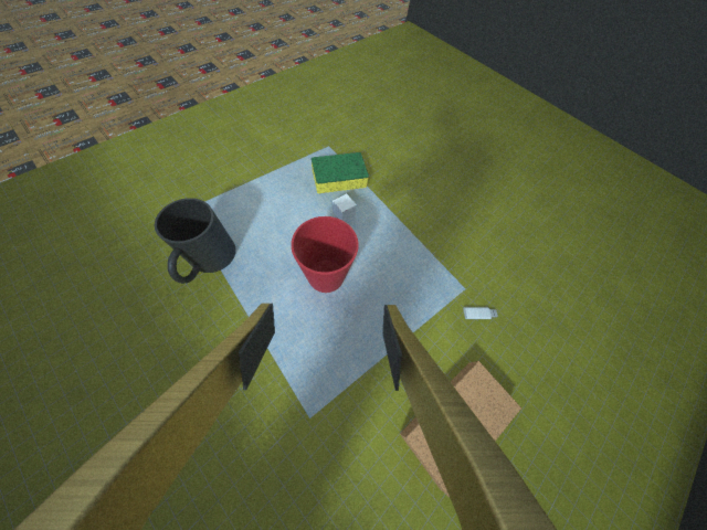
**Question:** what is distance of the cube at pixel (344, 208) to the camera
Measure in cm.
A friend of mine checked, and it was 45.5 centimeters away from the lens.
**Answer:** 45.5 centimeters.

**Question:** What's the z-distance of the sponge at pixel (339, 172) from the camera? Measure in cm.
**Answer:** 48.8 centimeters.

